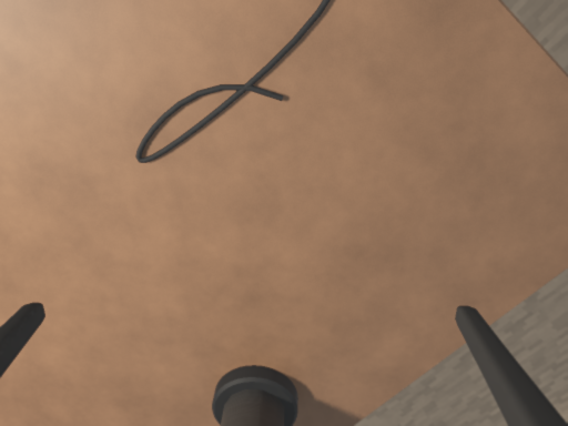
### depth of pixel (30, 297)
47 centimetres

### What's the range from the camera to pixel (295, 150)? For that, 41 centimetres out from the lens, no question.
41 centimetres

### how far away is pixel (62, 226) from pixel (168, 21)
21 centimetres

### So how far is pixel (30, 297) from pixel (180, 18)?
32 centimetres

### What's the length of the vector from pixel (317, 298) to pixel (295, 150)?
15 centimetres

